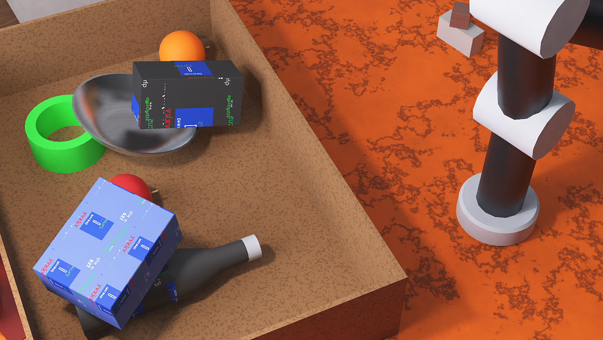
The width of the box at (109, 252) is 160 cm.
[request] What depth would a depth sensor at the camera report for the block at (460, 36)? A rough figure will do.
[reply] 142 cm
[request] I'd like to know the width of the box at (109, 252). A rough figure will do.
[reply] It looks closer to 12 cm, so I'd double-check that 160 cm.
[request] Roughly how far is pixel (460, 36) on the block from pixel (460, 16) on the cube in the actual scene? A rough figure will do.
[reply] 4 cm
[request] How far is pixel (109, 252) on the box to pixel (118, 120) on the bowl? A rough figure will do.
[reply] 30 cm
